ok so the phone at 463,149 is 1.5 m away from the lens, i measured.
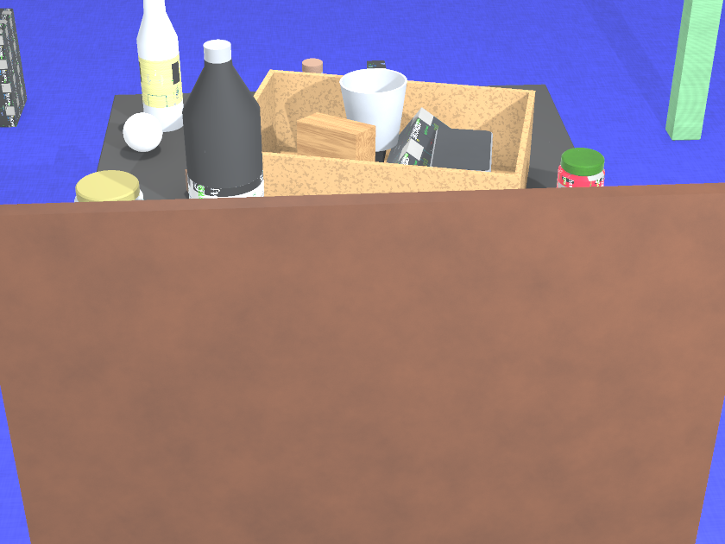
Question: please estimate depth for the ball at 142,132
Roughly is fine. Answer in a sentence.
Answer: That's 1.7 m.

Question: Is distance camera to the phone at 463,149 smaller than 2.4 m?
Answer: yes

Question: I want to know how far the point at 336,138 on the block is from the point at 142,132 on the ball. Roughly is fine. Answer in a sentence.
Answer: It comes to 0.3 m.

